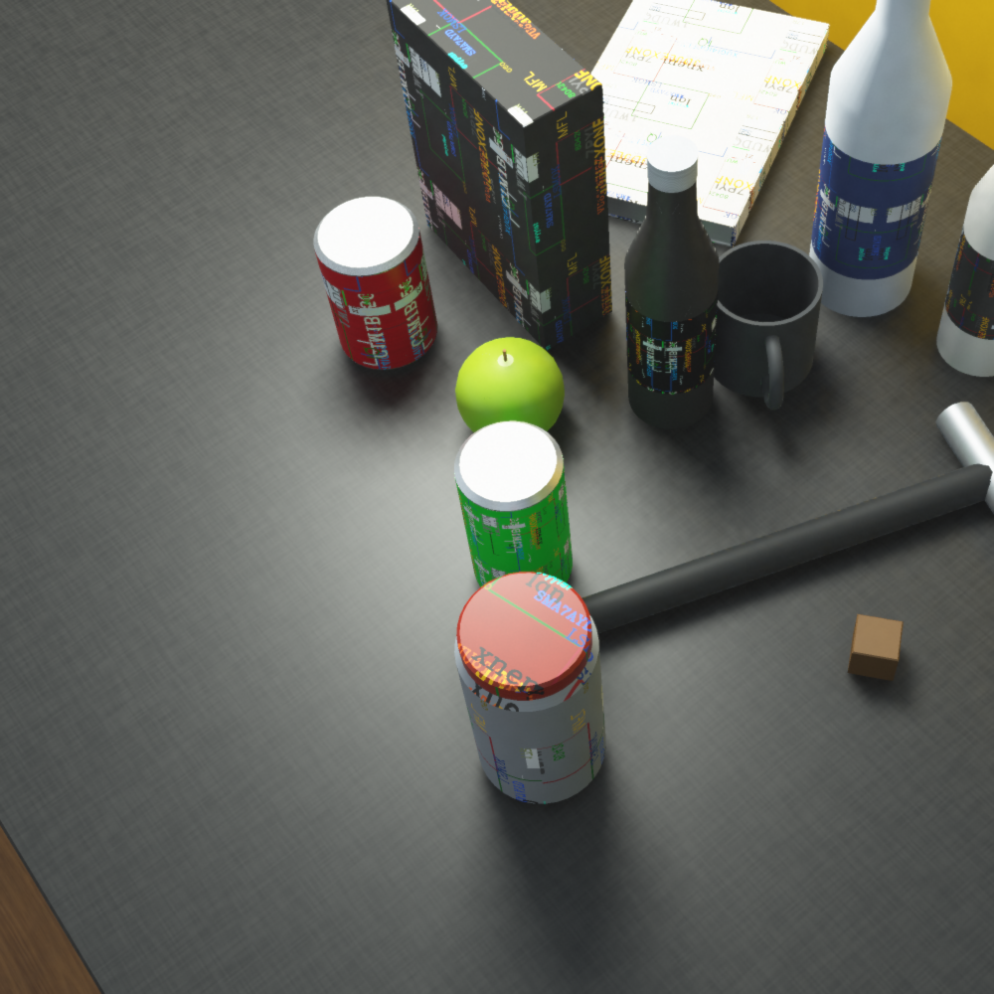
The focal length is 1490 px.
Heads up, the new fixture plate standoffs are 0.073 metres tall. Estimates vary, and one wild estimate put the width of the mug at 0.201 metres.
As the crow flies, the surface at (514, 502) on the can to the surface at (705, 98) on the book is 0.481 metres.
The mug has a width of 0.068 metres.
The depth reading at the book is 1.195 metres.
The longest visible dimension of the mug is 0.111 metres.
